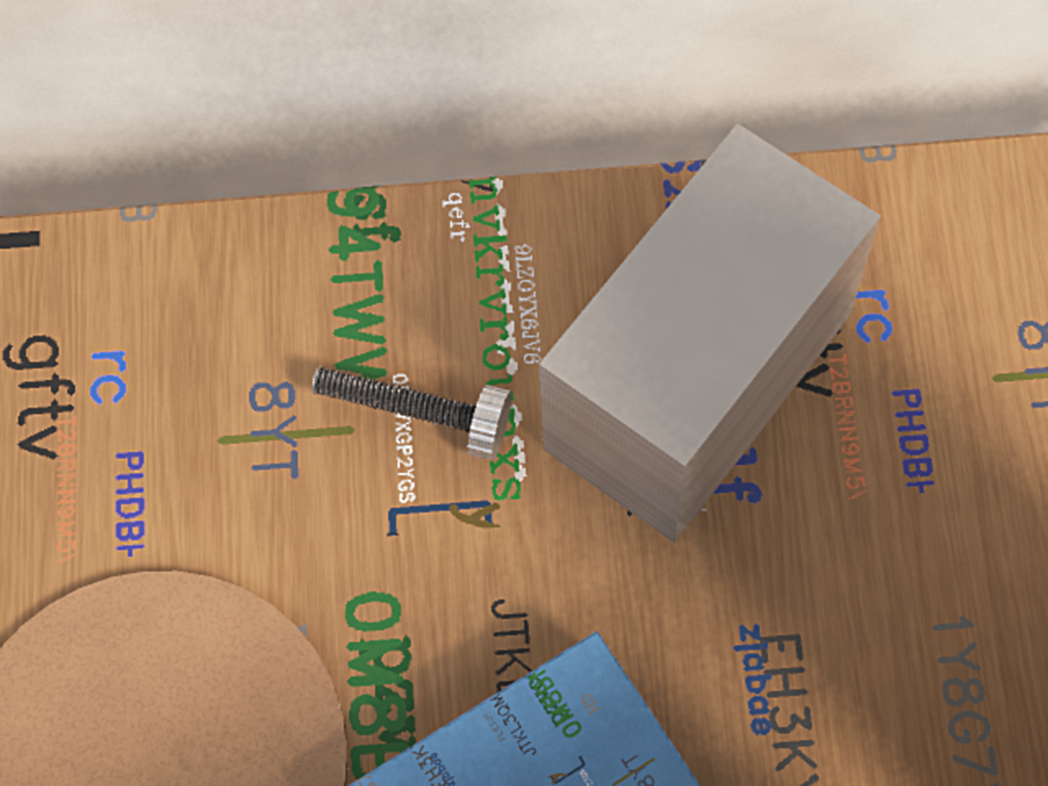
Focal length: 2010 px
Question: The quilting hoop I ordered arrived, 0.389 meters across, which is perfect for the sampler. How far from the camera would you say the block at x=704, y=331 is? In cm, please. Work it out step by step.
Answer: Real size ≈ 10.0 cm
Edges: (586, 480), (820, 177)
Size in pixels = √((820 − 586)² + (480 − 177)²) = 383 px
Distance from the camera = focal length × real size / size in pixels = 2010 × 10.0 / 383 = 52.5 cm
